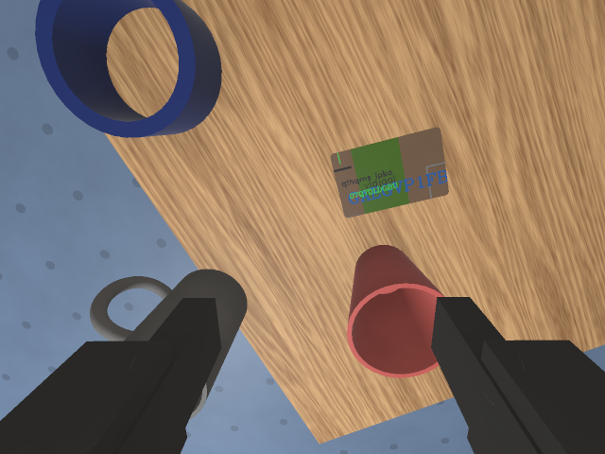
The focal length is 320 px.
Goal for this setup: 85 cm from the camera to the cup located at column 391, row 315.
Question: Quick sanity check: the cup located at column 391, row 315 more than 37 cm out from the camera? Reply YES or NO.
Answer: NO.

